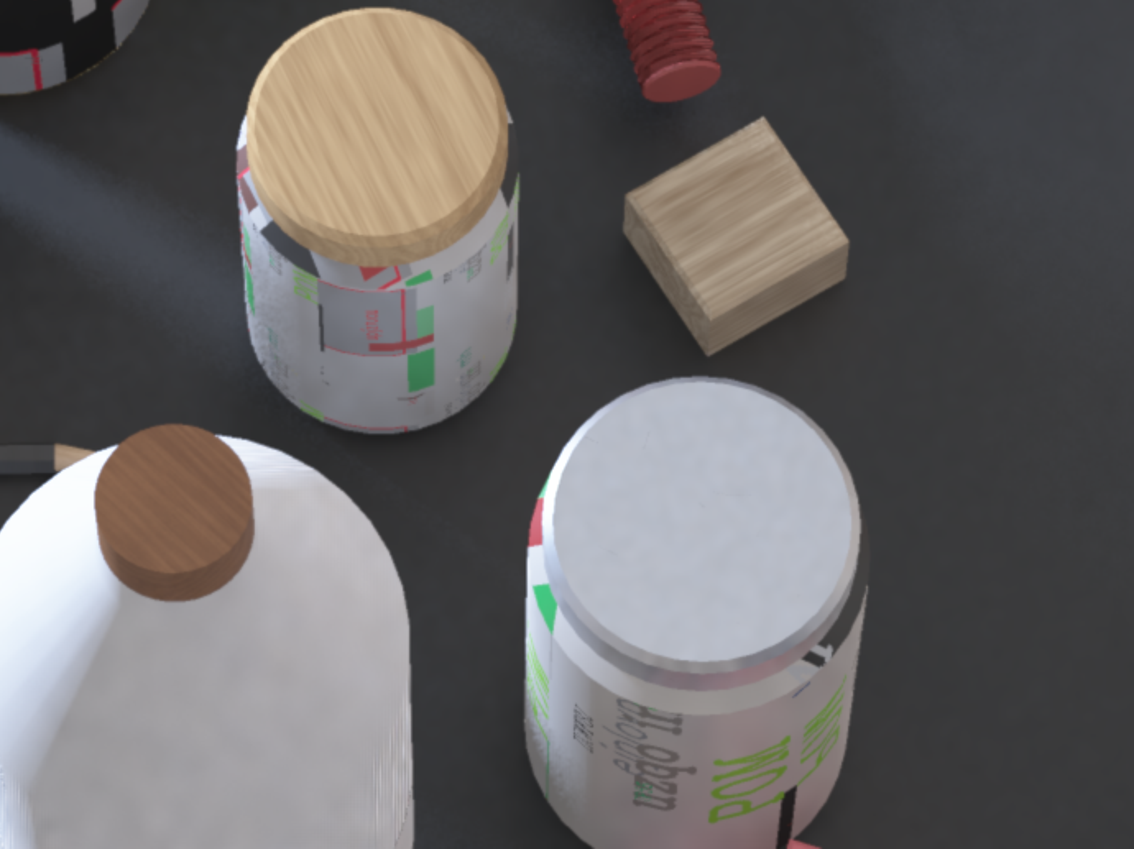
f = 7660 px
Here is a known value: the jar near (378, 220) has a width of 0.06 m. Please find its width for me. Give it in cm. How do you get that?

Physical span = 6.0 cm (your figure)
There's nothing to calculate: the width is 6.0 cm.
